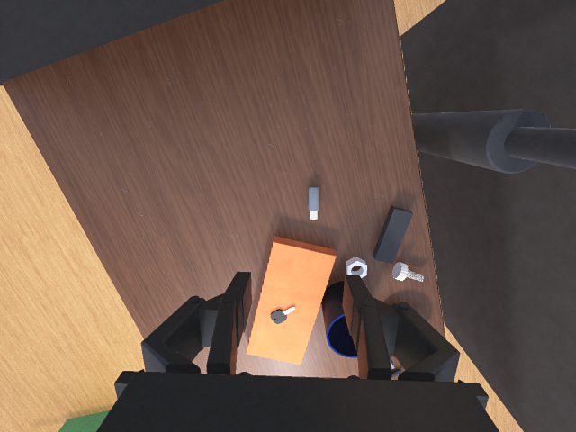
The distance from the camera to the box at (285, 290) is 19.1 in.
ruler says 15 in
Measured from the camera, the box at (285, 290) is 15 in away.
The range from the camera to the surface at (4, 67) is 11.5 in.
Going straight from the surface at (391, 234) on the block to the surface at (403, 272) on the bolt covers 2.1 in.
